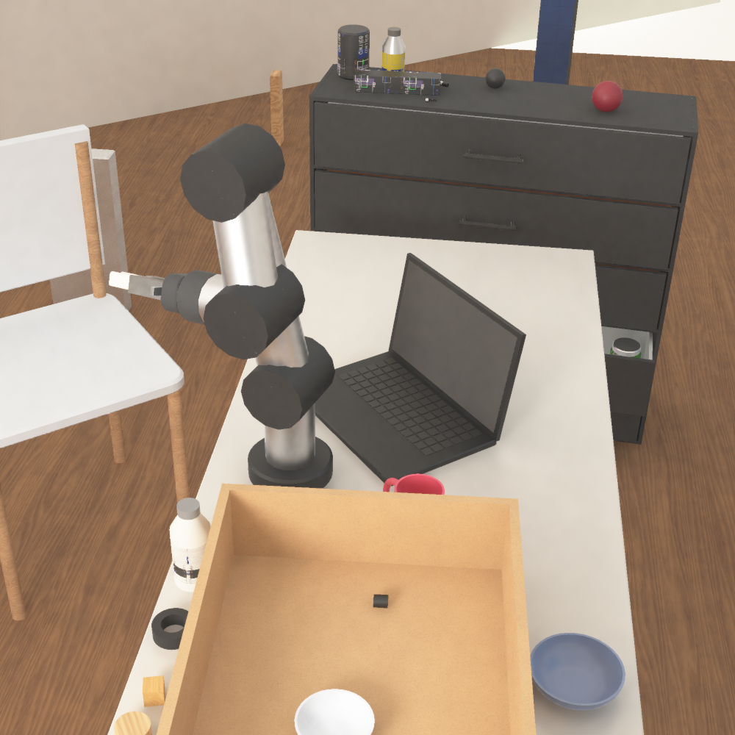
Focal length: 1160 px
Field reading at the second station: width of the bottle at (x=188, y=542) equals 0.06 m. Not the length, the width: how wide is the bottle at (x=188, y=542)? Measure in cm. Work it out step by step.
Physical size: about 6.0 cm (given)
Answer: 6.0 cm
